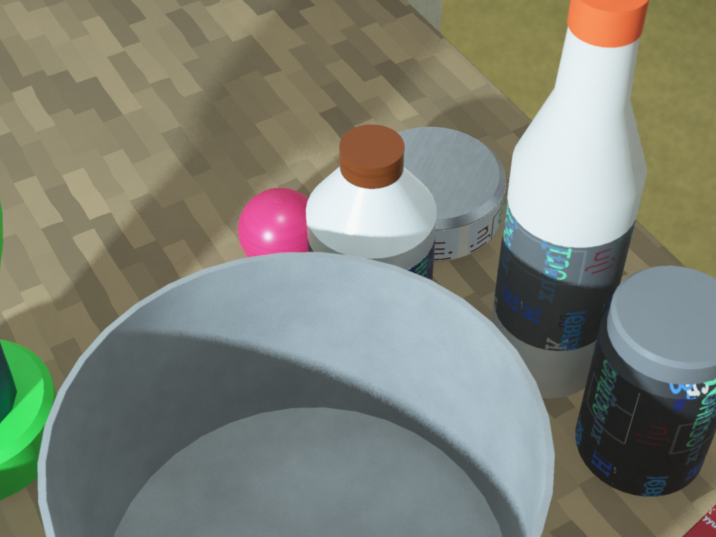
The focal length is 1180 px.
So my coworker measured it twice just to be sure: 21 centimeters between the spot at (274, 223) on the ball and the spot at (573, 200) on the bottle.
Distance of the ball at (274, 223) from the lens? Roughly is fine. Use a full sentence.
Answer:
Seen from the camera, the ball at (274, 223) lies at a depth of 71 centimeters.
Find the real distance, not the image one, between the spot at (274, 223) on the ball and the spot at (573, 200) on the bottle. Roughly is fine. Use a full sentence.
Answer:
The distance from the spot at (274, 223) on the ball to the spot at (573, 200) on the bottle is 21 centimeters.
